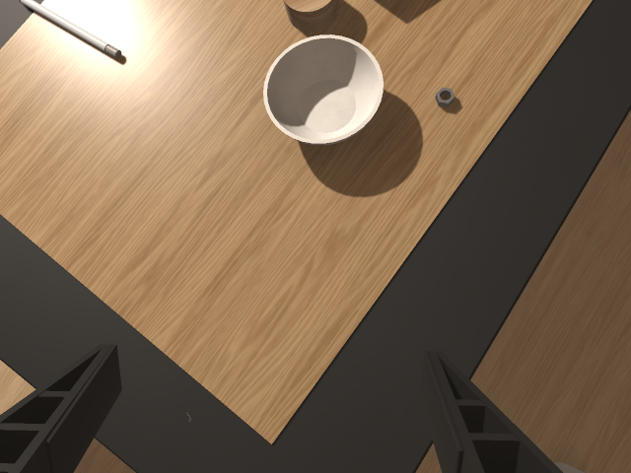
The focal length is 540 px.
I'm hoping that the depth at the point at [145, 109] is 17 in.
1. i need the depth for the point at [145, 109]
18 in.
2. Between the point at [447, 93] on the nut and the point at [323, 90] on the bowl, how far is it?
4 in.
